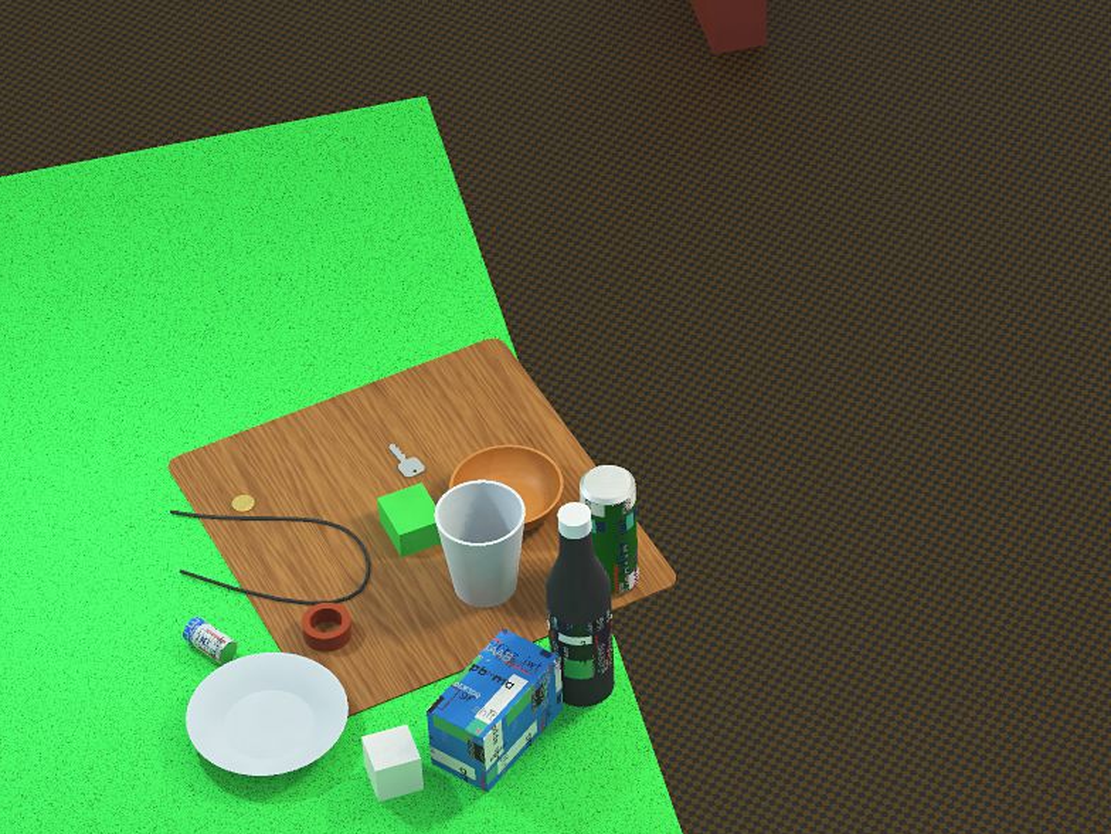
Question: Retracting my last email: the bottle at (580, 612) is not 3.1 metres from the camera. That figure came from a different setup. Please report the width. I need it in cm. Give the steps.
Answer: Distance from the camera: about 342.2 cm
Edge pixels: (548, 606), (610, 602)
Size in pixels = sqrt((610 - 548)^2 + (606 - 602)^2) = 62 px
Focal length: about 3710 px
True size = distance from the camera * size in pixels / focal length = 342.2 * 62 / 3710 = 5.7 cm
